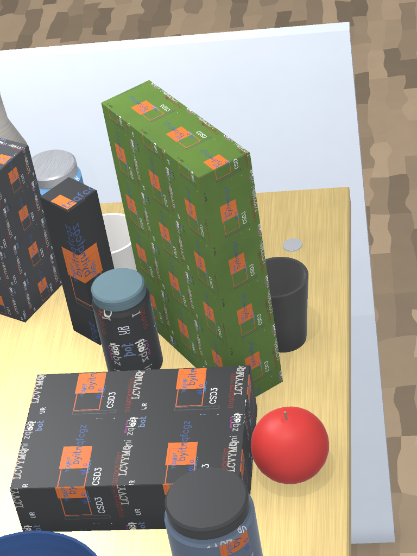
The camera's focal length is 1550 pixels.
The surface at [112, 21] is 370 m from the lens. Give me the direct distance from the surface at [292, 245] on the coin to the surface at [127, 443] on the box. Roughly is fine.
0.4 m
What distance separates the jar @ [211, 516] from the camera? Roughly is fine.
1.3 m
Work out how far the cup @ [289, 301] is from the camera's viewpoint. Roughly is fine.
1.6 m
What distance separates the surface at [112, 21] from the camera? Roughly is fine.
370 m can't be right. It looks like about 3.9 m.
